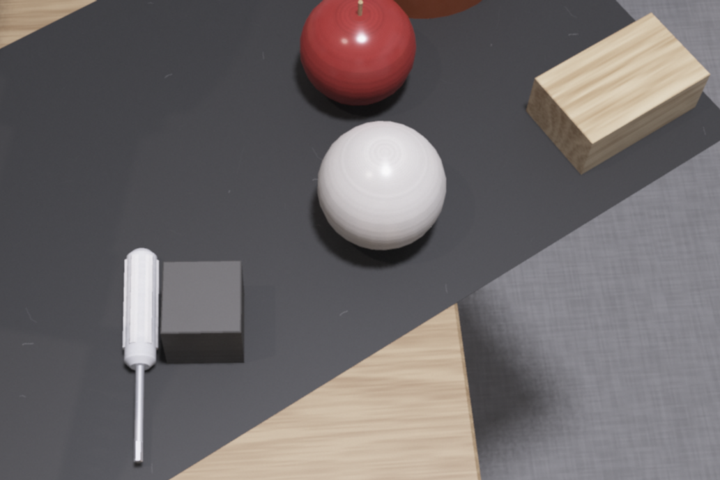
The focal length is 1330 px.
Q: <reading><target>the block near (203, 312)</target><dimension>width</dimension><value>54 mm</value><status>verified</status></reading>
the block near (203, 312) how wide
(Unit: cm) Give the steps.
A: Real span = 5.4 cm (given)
Answer: 5.4 cm
